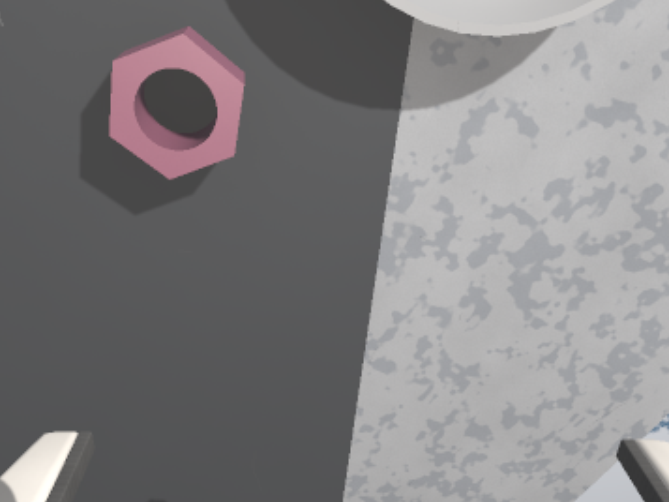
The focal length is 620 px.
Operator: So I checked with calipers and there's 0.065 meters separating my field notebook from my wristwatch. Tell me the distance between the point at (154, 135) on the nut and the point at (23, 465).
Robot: About 0.127 meters, straight-line.
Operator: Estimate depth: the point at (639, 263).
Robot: Depth: 0.259 meters.
